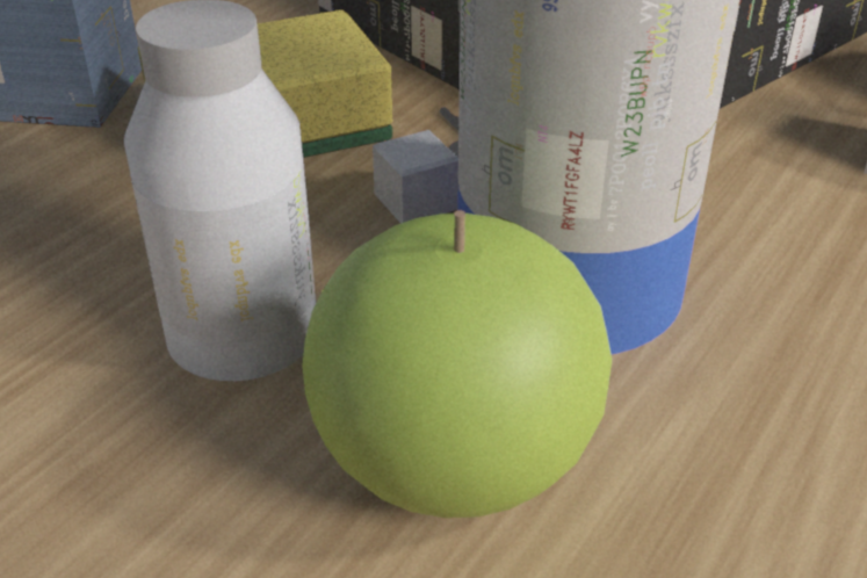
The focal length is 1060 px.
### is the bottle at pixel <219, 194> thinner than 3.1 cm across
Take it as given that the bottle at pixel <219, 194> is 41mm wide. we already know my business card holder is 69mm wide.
no

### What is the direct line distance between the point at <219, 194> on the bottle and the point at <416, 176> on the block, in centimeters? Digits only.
9.6

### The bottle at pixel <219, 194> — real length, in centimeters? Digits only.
9.9

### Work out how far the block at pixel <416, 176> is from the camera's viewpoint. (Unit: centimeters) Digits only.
33.6

